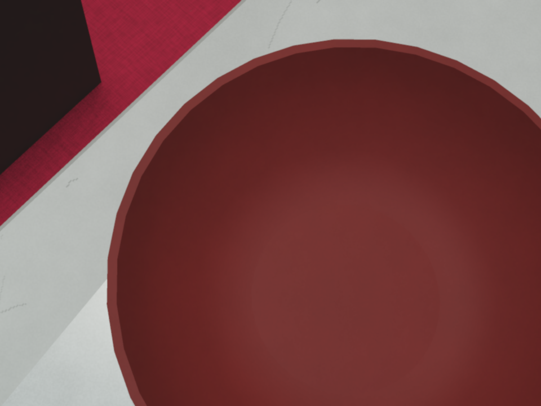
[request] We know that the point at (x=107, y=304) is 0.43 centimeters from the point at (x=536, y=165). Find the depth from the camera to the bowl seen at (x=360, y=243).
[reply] roughly 30.2 centimeters
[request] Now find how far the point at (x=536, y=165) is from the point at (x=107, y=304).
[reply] I think there's been a mix-up: it looks like 15.2 centimeters, not 0.43 centimeters.
